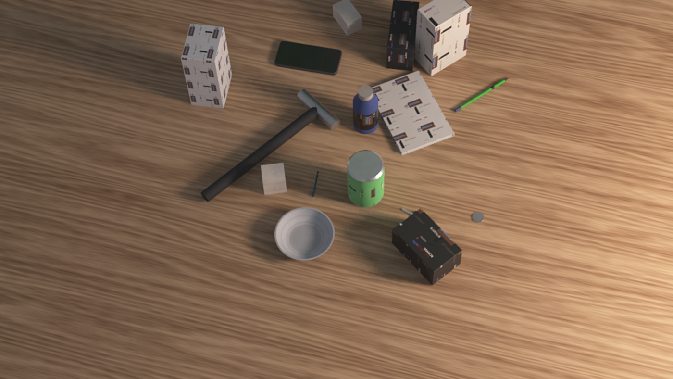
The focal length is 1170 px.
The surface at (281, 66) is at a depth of 8.4 ft.
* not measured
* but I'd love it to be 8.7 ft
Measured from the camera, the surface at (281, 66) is 8.4 ft away.
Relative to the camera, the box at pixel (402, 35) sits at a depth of 8.2 ft.
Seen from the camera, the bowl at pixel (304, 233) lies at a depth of 7.7 ft.
